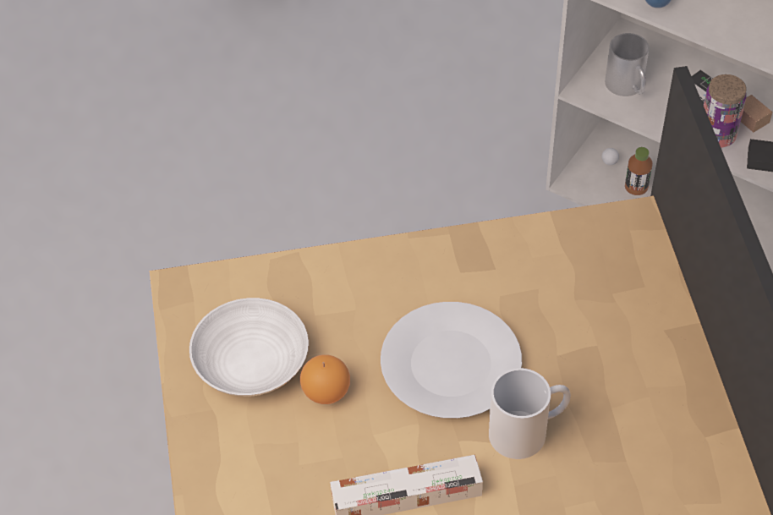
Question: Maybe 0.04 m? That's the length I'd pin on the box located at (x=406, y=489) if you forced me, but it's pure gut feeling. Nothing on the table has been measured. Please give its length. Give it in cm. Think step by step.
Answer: Depth ≈ 202.2 cm
Edges: (333, 502), (480, 474)
Apparent size = √((480 - 333)² + (502 - 474)²) = 150 px
Focal length ≈ 1500 px
True size = depth · apparent size / focal length = 202.2 · 150 / 1500 = 20.2 cm
